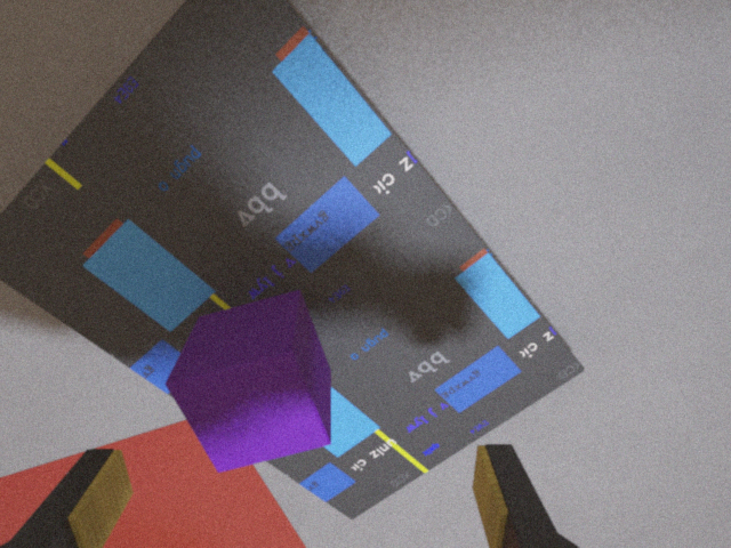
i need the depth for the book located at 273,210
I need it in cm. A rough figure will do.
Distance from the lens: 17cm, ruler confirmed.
17cm from the camera.
